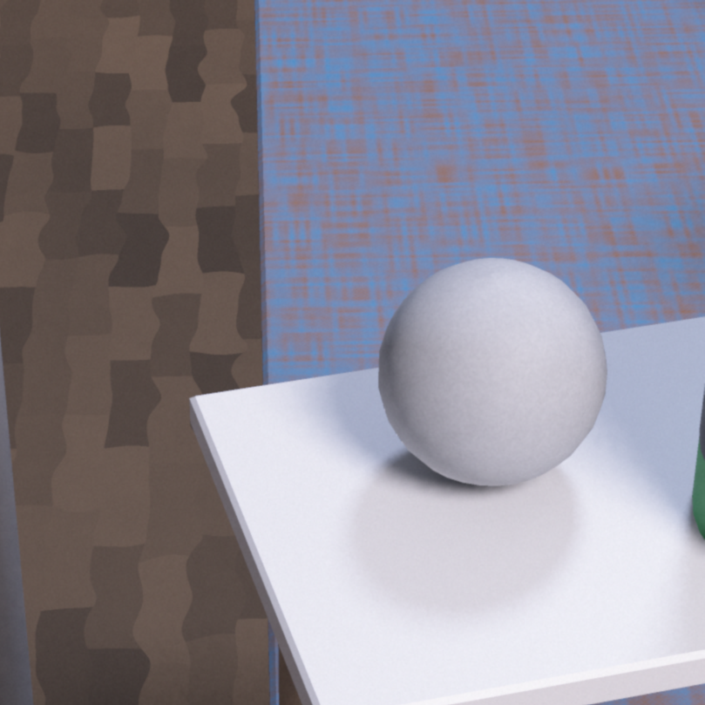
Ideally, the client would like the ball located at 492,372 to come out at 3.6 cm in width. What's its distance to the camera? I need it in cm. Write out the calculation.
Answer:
Actual span ≈ 4.2 cm
Edge pixels: (378, 372), (606, 372)
Span in pixels = 606 - 378 = 228 px
Focal length ≈ 2350 px
Distance = focal length × actual span / span in pixels = 2350 × 4.2 / 228 = 43.3 cm
